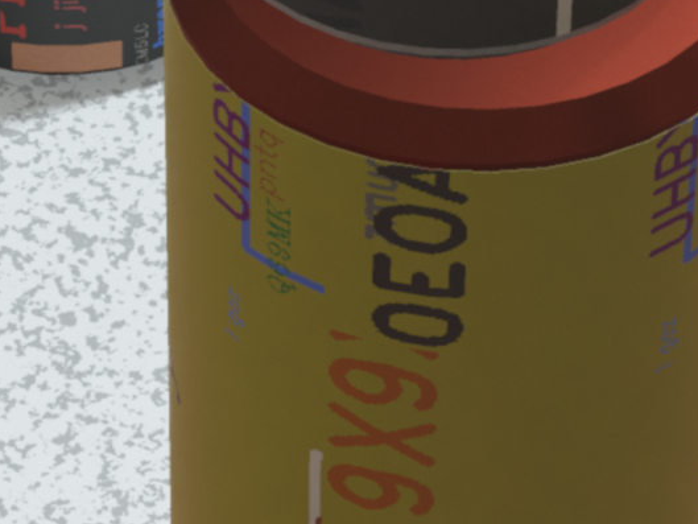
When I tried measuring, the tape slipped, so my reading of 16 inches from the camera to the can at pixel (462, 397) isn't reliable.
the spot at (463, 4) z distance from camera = 21.9 inches.
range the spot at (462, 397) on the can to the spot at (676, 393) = 1 inch.
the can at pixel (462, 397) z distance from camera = 23 inches.
